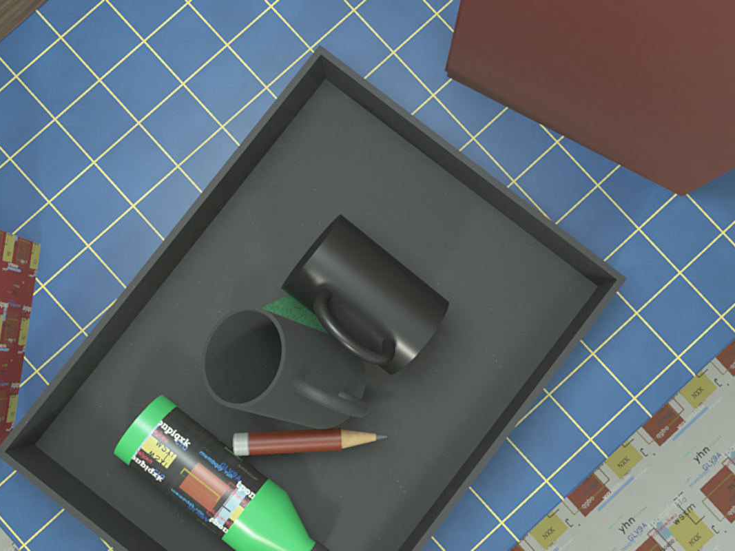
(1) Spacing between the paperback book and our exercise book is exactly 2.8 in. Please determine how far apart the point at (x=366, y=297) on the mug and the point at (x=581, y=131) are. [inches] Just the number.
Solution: 9.2
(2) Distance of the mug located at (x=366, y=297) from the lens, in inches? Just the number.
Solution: 30.9
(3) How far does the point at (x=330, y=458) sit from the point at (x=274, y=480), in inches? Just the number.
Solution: 1.9
